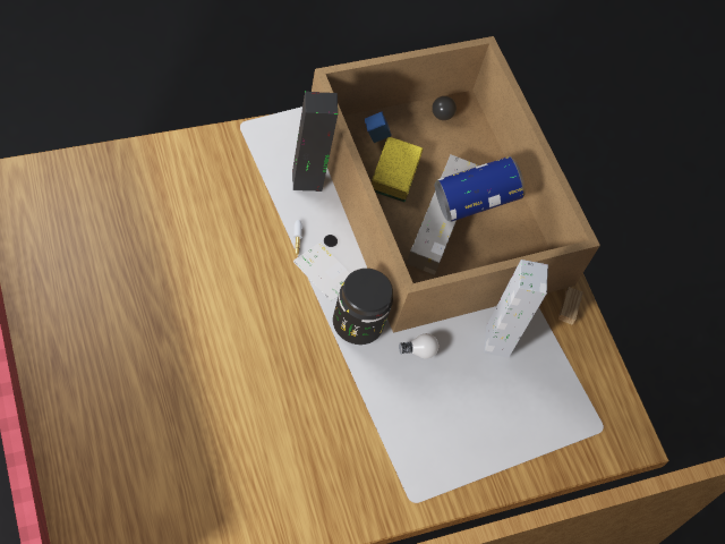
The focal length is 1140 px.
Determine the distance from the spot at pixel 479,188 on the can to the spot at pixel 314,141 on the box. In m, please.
About 0.25 meters.
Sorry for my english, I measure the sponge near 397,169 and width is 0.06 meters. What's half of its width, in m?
0.03 meters.
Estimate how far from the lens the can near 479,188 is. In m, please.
About 1.74 meters.
